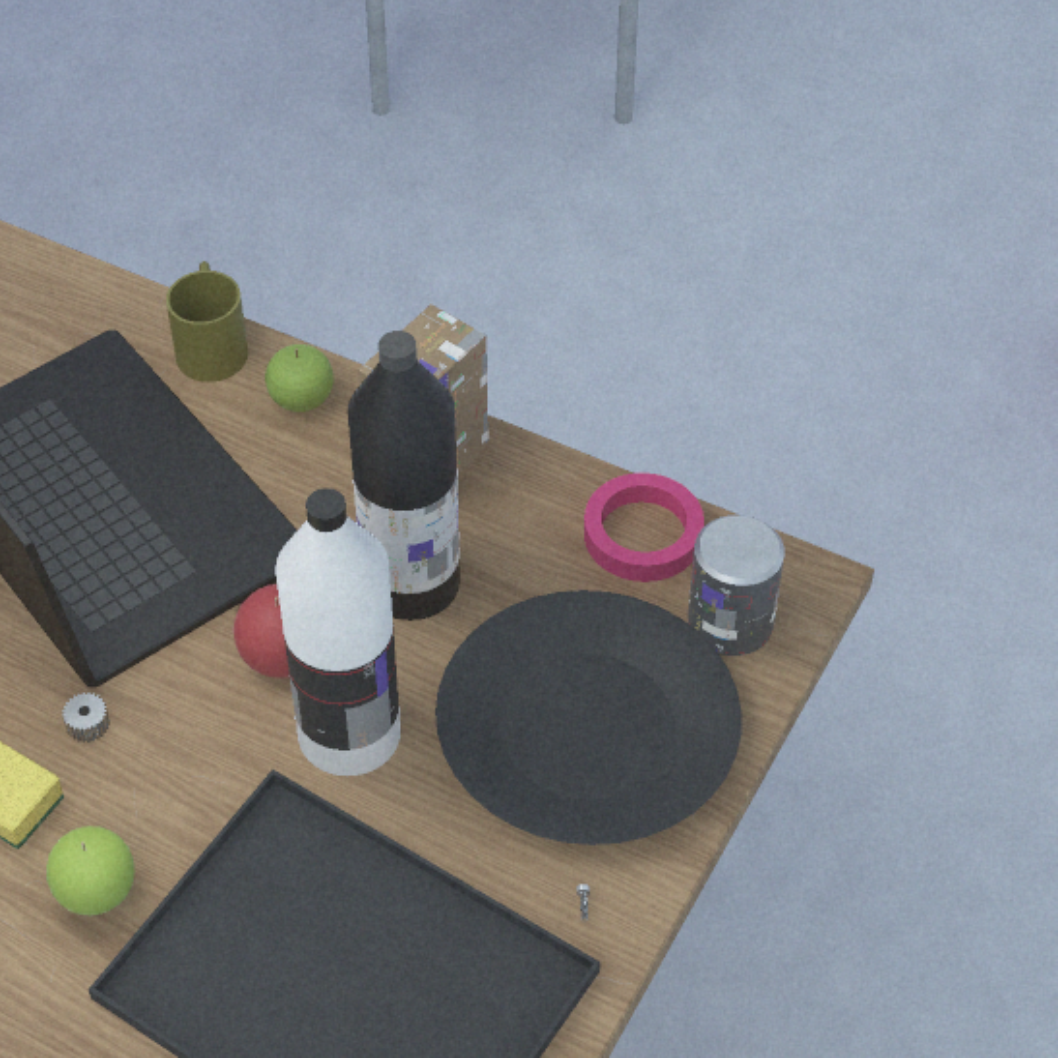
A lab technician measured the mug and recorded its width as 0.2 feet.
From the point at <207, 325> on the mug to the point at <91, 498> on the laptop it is 0.6 feet.
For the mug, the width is 0.2 feet.
